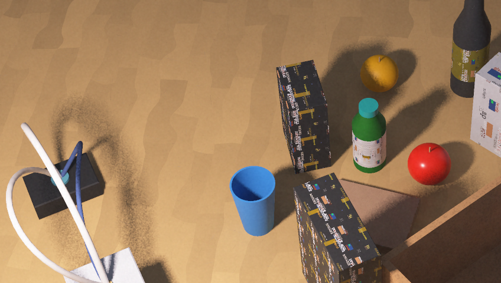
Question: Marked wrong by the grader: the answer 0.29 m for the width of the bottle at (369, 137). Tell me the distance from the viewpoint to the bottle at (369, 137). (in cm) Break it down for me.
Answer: Actual size ≈ 5.2 cm
Edge pixels: (352, 135), (386, 135)
Size in the image = 386 - 352 = 34 px
Focal length ≈ 1160 px
Depth = focal length · actual size / size in the image = 1160 · 5.2 / 34 = 177.4 cm
